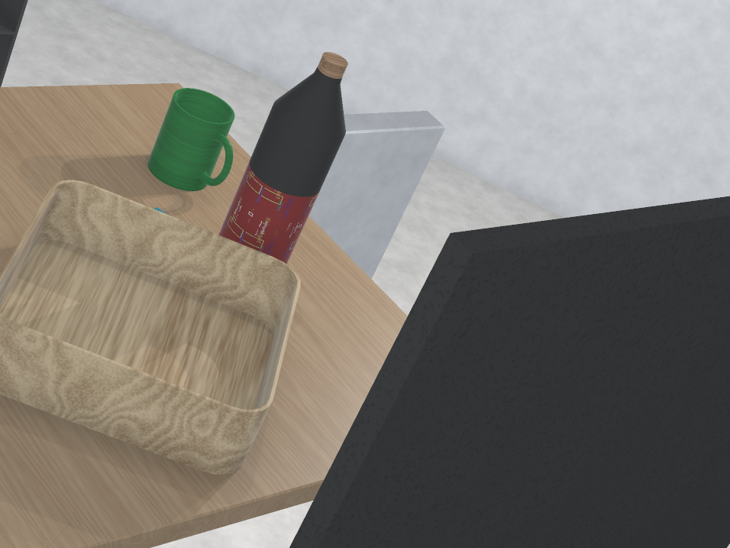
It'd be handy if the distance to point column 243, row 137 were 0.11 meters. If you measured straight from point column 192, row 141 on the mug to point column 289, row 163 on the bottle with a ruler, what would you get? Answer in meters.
0.25 meters
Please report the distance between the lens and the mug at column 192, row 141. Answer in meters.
1.92 meters
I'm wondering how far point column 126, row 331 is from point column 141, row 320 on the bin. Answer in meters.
0.03 meters
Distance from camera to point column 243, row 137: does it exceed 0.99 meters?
yes
